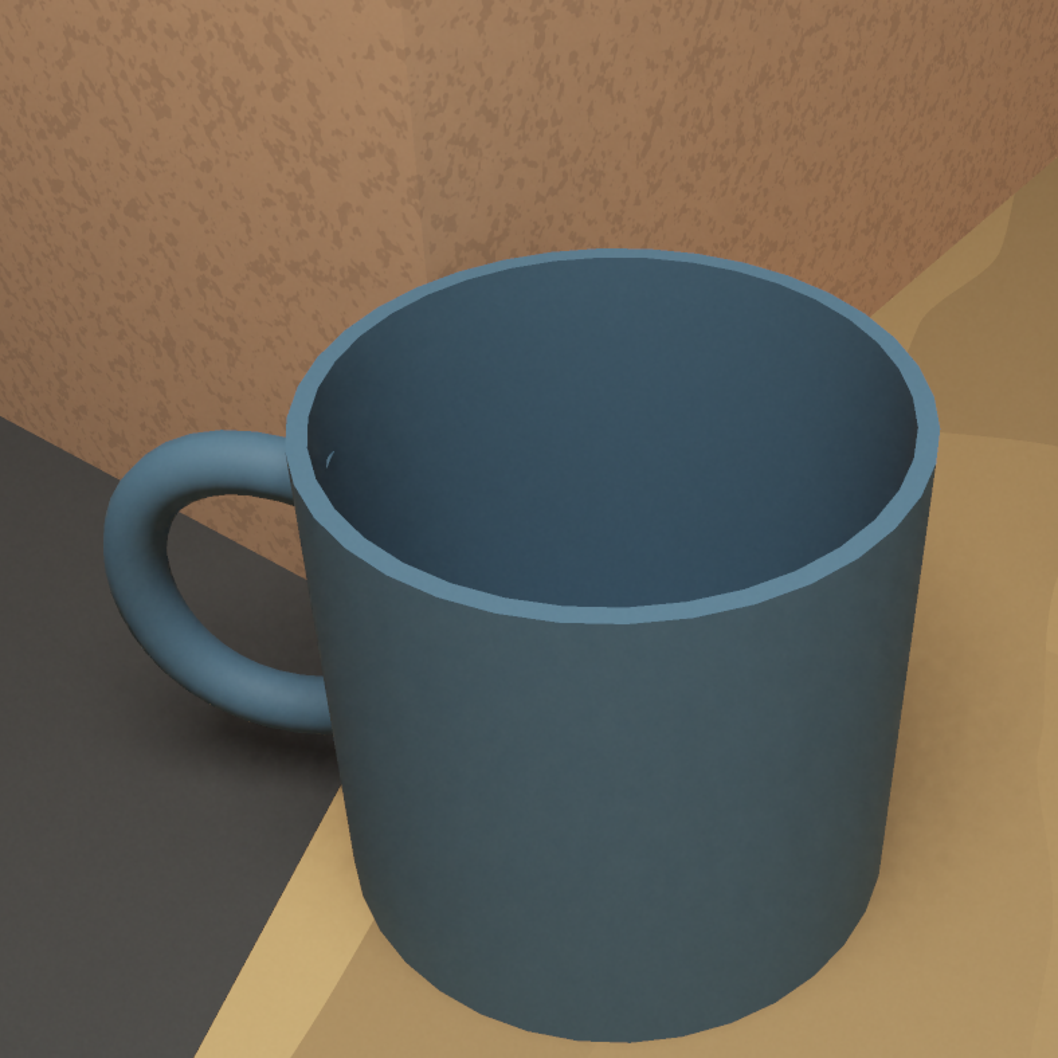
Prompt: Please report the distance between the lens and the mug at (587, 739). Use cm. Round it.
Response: About 21 cm

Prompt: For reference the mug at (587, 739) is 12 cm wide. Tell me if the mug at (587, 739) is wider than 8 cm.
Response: Yes

